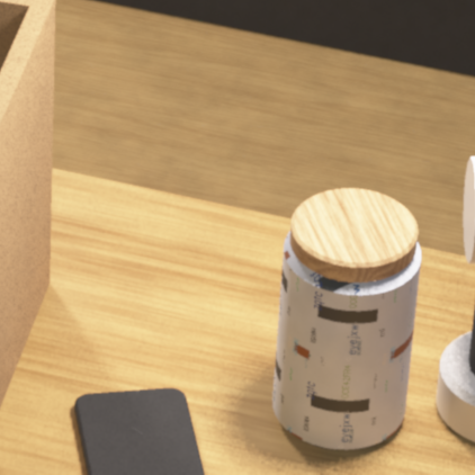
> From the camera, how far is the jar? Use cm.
It's about 205 cm away.
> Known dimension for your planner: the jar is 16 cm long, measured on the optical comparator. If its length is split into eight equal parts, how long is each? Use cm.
It works out to 2 cm.
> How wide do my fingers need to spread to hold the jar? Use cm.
8 cm wide.
